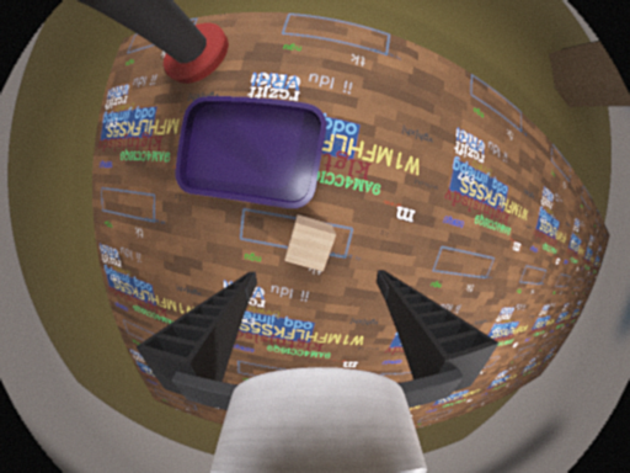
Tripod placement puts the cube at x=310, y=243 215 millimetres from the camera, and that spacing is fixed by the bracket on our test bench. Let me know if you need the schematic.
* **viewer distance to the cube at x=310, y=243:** 215 millimetres
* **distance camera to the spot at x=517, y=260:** 285 millimetres
